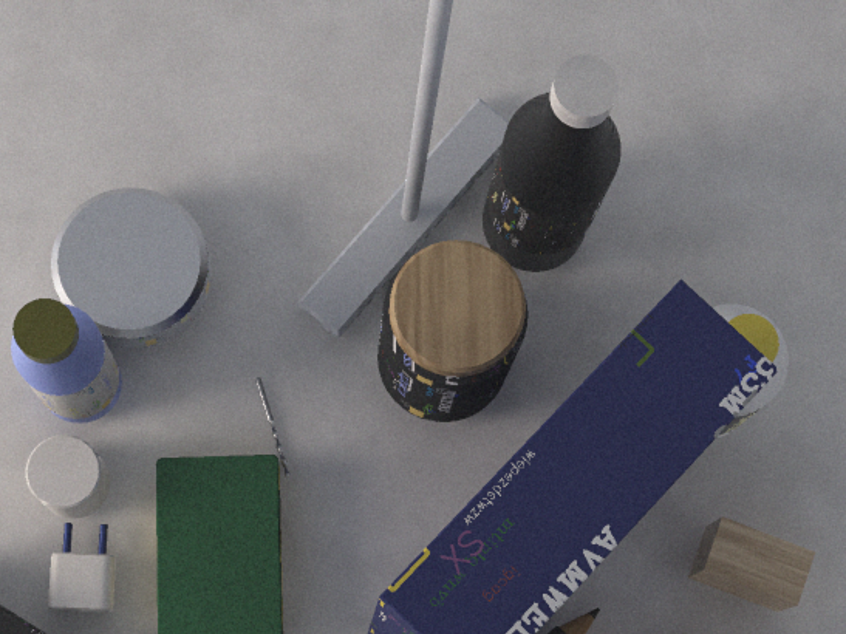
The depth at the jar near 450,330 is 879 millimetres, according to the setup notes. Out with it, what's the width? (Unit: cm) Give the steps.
Depth ≈ 87.9 cm (given)
Edges: (383, 302), (514, 358)
Apparent size = √((514 - 383)² + (358 - 302)²) = 142 px
Focal length ≈ 1940 px
Physical size = depth × apparent size / focal length = 87.9 × 142 / 1940 = 6.4 cm
